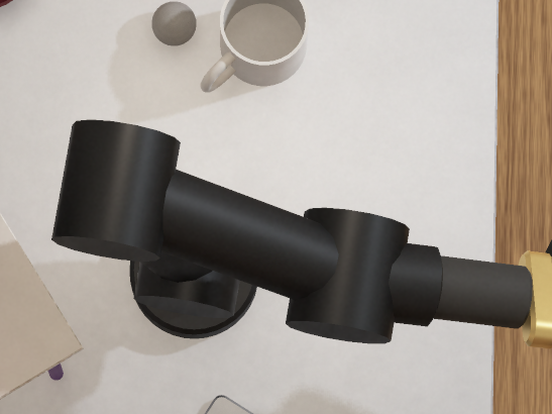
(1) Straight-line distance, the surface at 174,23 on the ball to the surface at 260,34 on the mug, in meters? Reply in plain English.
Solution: It comes to 0.08 m.
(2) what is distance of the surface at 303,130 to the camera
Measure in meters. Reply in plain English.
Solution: The camera is 3.27 m from the surface at 303,130.
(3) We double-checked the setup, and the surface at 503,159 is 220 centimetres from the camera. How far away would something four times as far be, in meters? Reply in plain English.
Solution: That would be 8.8 m.
